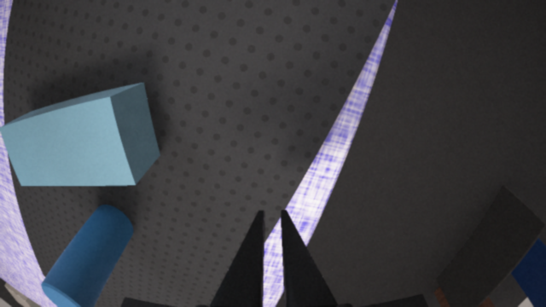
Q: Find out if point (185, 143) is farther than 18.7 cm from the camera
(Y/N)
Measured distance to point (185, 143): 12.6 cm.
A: N
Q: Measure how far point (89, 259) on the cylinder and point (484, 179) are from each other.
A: roughly 133.5 cm
